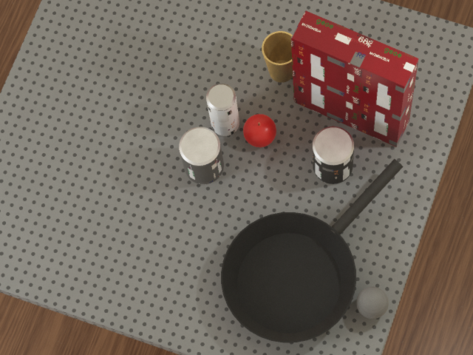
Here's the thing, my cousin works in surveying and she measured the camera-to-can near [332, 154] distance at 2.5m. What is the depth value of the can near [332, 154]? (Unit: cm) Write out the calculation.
Distance ≈ 250.0 cm, as given
So the depth is 250.0 cm.
